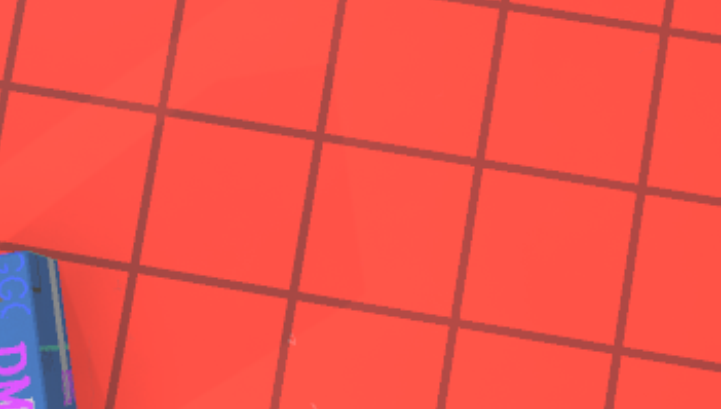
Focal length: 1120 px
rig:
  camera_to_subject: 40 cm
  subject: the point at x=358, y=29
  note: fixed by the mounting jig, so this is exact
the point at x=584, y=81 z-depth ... 40 cm.
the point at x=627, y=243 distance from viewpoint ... 40 cm.
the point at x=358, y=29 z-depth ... 40 cm.
